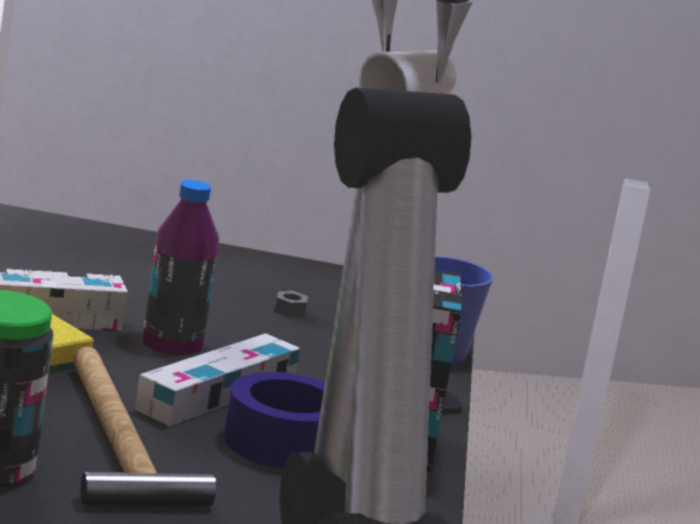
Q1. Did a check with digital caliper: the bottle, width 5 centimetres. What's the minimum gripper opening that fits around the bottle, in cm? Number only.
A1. 5

